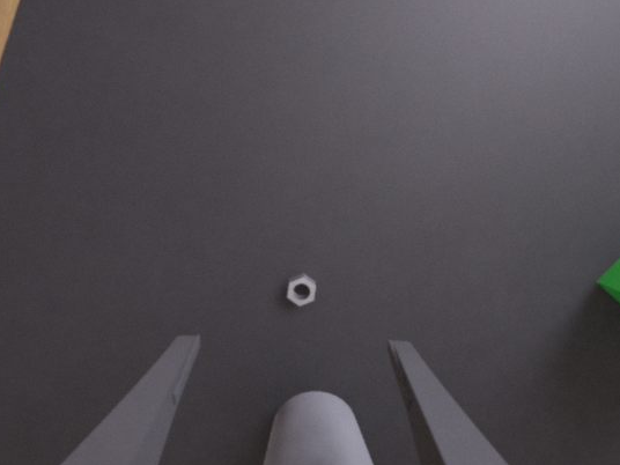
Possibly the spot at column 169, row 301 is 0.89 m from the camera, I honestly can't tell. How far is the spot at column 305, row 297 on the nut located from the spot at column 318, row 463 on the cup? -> around 0.07 m
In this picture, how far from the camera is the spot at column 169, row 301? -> around 0.194 m
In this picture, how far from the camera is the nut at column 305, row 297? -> around 0.19 m
